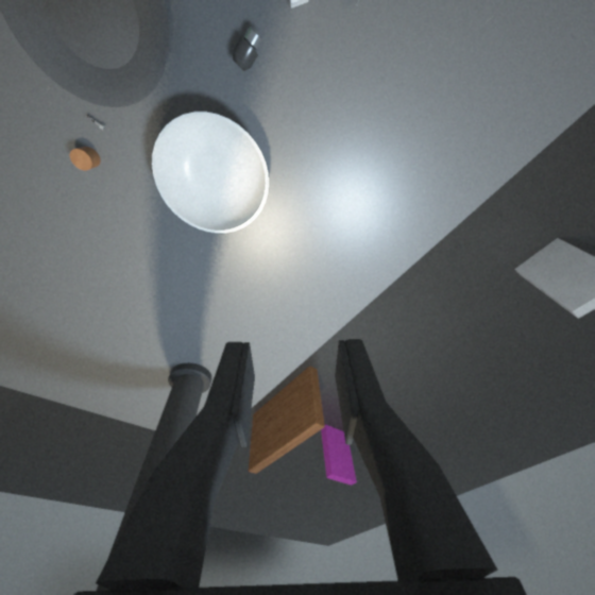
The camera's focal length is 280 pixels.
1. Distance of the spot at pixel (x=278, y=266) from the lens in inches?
18.2 inches
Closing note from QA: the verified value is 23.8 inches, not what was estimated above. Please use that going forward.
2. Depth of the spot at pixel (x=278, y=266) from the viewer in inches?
23.8 inches
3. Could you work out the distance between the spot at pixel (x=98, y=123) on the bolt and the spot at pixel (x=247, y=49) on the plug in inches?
10.2 inches
